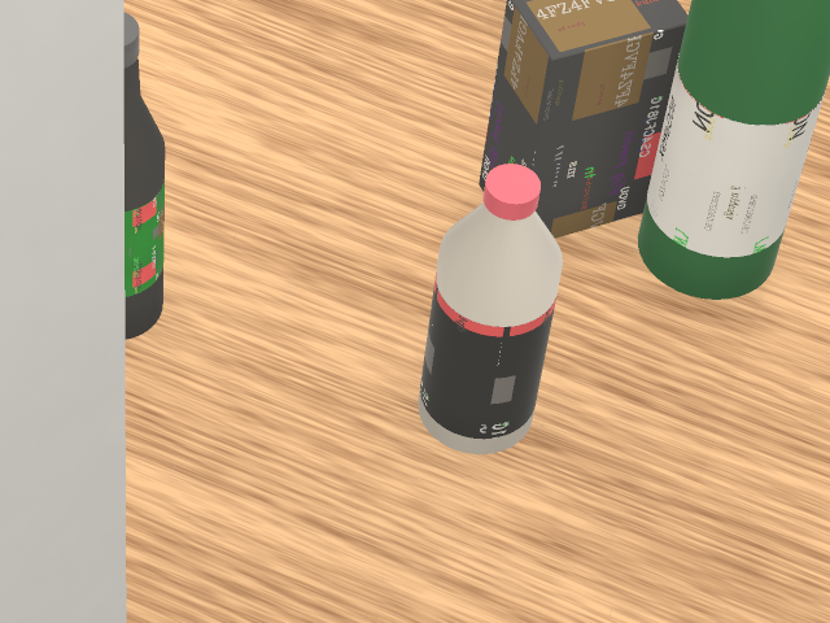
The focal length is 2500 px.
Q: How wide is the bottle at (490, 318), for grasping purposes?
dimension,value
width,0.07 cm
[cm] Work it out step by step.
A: 0.07 cm can't be right, so I'll go by the picture.
Distance ≈ 141.0 cm
Edges: (432, 298), (551, 318)
Size in pixels = √((551 − 432)² + (318 − 298)²) = 121 px
Actual size = distance × size in pixels ÷ focal length = 141.0 × 121 ÷ 2500 = 6.8 cm
